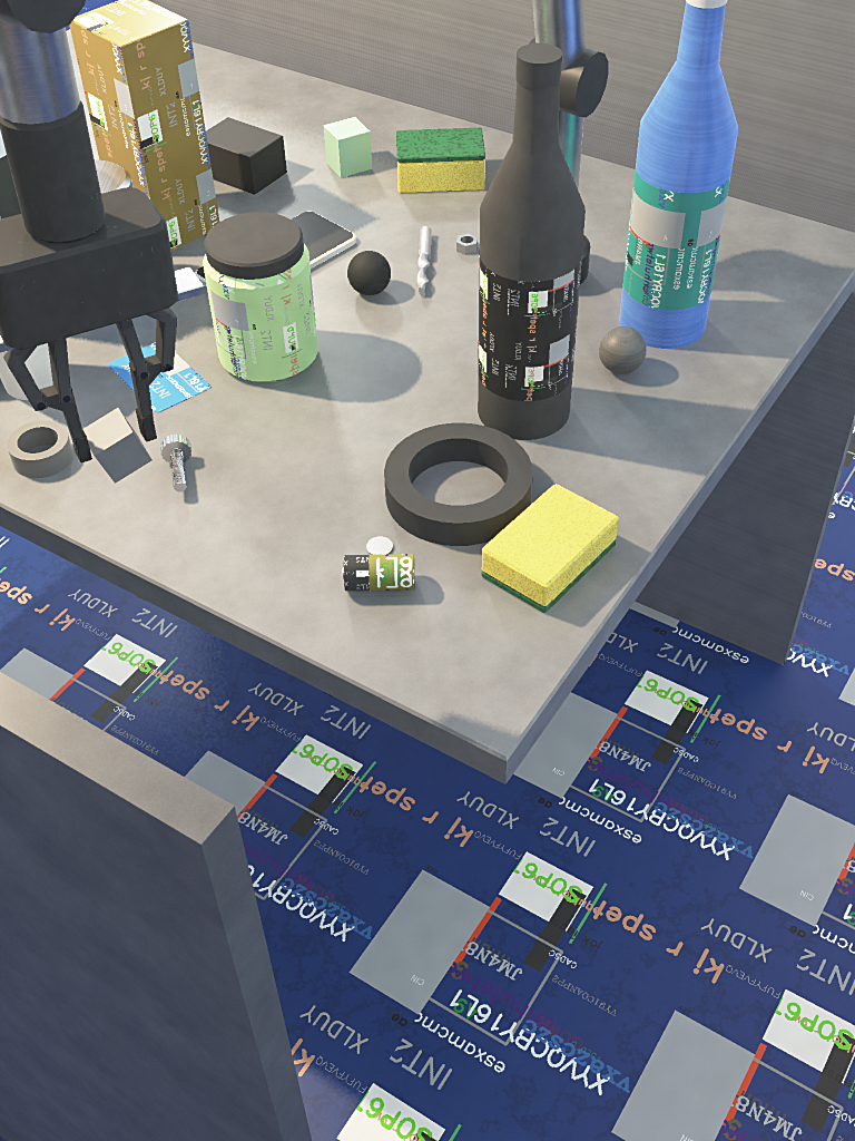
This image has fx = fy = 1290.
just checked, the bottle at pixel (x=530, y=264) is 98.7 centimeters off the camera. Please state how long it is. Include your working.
Distance ≈ 98.7 cm, as given
Endpoints: (528, 439), (535, 44)
Span in the image = √((535 - 528)² + (439 - 44)²) = 395 px
True span = distance · span in the image / focal length = 98.7 · 395 / 1290 = 30.2 cm
